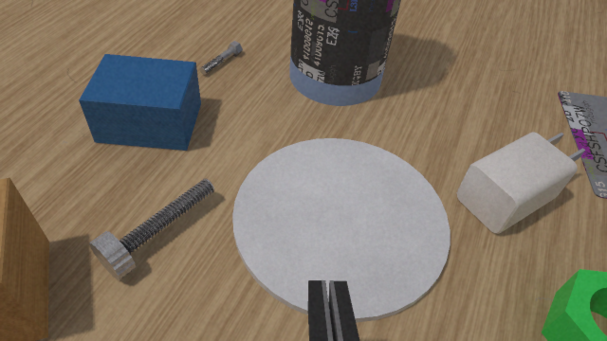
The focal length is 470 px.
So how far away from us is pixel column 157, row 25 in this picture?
12.5 inches.
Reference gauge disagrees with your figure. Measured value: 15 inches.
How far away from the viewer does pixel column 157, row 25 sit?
15 inches.
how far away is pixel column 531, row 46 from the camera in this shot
15.7 inches.
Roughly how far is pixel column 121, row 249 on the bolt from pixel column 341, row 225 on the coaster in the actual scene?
4.4 inches.
